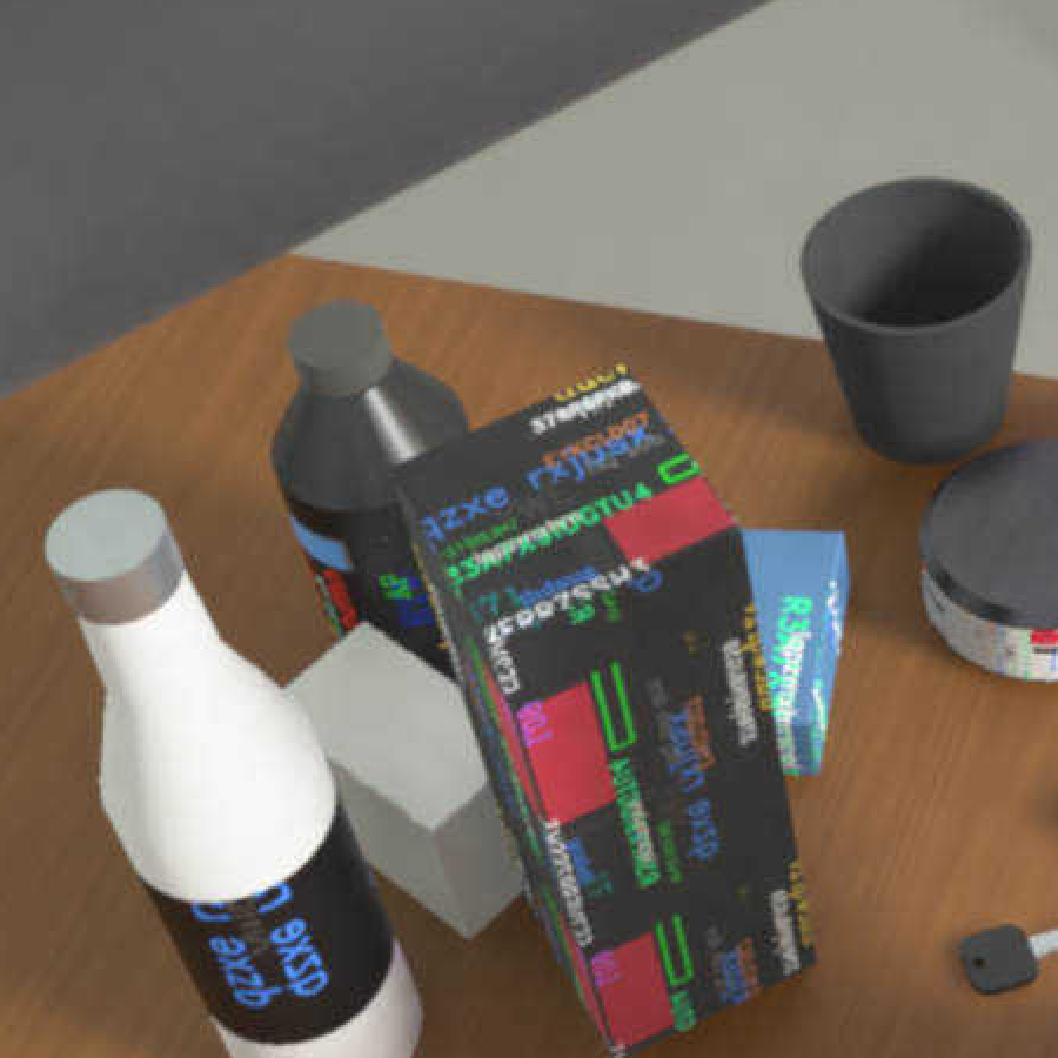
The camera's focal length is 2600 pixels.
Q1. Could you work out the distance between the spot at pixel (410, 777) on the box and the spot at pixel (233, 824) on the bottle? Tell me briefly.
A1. 116mm

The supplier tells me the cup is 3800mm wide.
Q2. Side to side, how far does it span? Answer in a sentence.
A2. It looks closer to 68mm, so I'd double-check that 3800mm.

